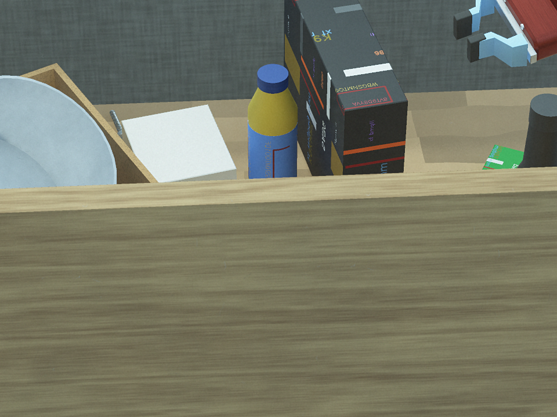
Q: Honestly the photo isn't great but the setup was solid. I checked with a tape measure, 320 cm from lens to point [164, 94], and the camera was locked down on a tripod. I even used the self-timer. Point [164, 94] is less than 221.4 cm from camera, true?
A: No
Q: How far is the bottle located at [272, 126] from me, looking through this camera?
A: ~254.9 cm
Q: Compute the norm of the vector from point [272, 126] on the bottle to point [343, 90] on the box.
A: ~14.1 cm
